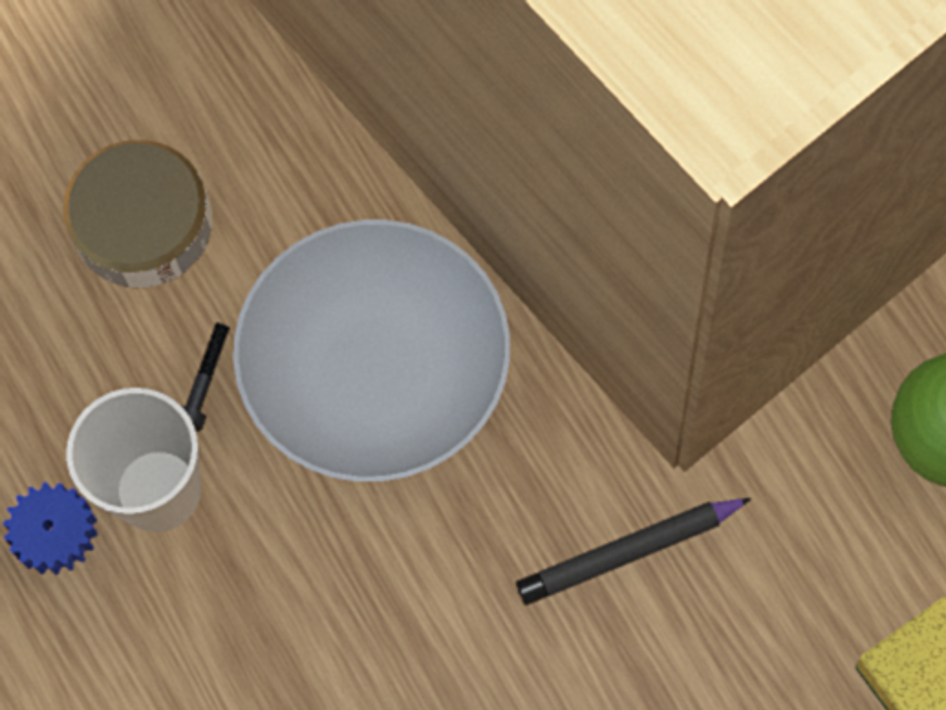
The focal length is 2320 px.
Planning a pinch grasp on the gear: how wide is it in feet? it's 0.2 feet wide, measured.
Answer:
0.2 feet
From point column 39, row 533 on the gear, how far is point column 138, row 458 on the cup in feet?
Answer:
0.3 feet
